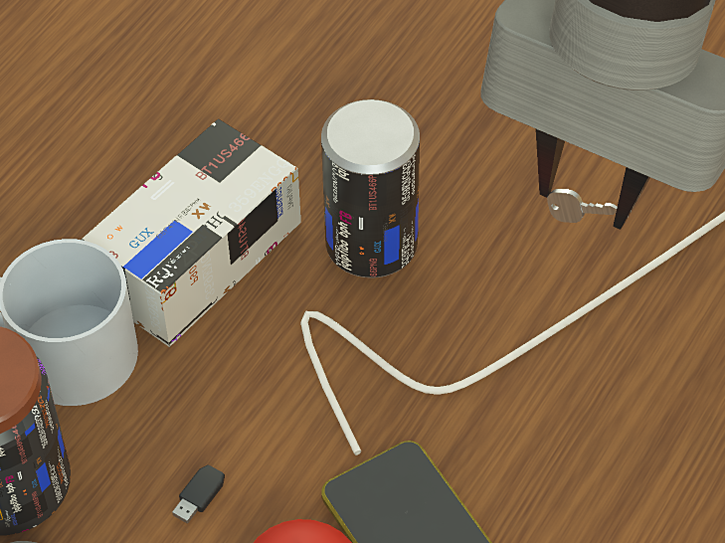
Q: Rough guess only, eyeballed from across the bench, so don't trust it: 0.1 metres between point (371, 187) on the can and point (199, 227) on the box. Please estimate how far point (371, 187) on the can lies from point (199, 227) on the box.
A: 0.125 metres.
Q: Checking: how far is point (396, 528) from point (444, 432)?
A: 0.084 metres.
